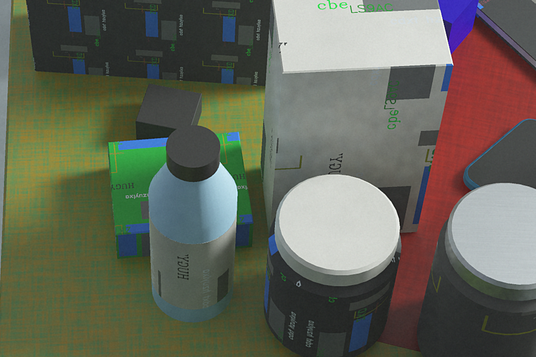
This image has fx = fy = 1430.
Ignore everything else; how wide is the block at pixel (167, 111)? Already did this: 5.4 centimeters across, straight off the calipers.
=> 5.4 centimeters
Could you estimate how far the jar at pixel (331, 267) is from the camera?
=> 107.2 centimeters
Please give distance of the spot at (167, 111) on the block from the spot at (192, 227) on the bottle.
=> 23.4 centimeters
